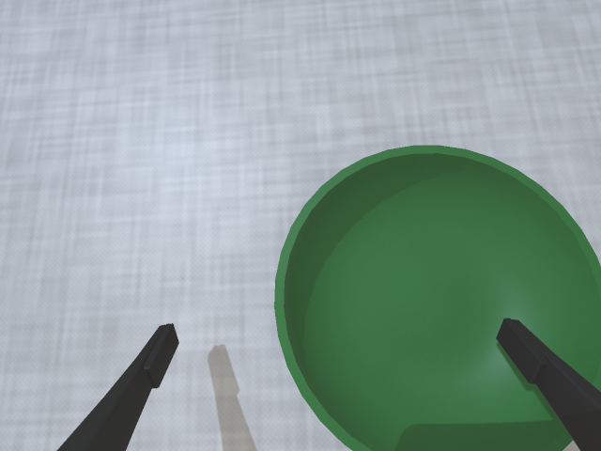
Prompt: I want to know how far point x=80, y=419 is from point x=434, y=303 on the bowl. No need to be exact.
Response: The distance is about 14 cm.

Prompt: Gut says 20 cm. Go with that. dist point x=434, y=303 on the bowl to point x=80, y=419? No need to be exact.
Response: 14 cm or so.

